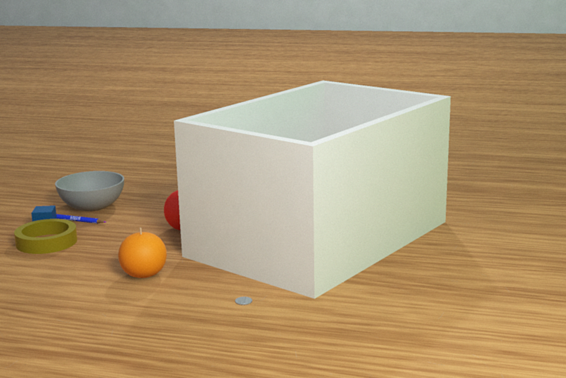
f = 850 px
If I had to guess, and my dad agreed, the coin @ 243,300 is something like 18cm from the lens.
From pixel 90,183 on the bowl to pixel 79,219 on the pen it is 14.1cm.
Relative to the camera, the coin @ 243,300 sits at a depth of 117.5cm.
